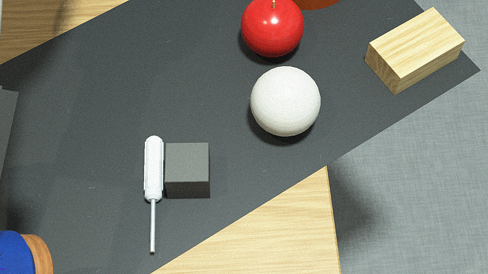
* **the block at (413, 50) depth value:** 0.725 meters
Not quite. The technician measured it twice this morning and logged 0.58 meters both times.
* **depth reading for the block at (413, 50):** 0.58 meters
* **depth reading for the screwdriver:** 0.542 meters
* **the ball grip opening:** 0.052 meters
